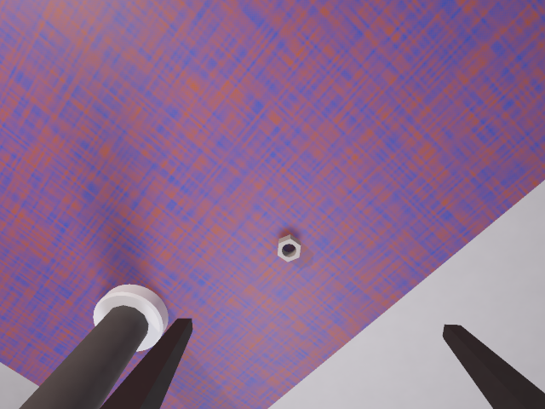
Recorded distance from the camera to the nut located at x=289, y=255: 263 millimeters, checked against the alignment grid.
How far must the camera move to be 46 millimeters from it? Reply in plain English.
It works out to 217 millimeters.
